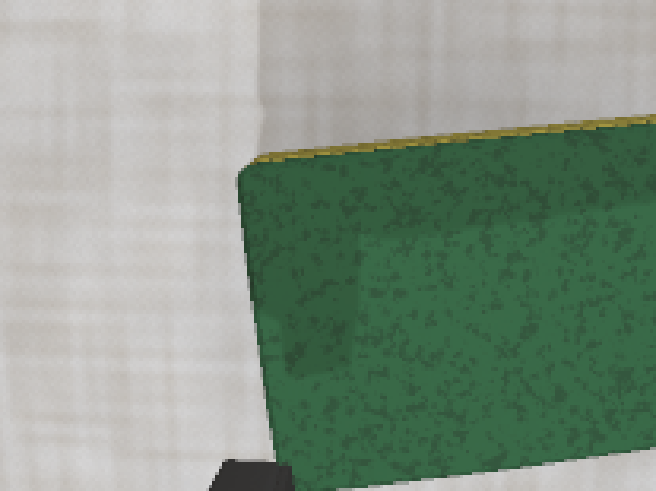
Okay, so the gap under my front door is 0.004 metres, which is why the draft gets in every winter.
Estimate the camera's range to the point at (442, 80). 0.19 metres
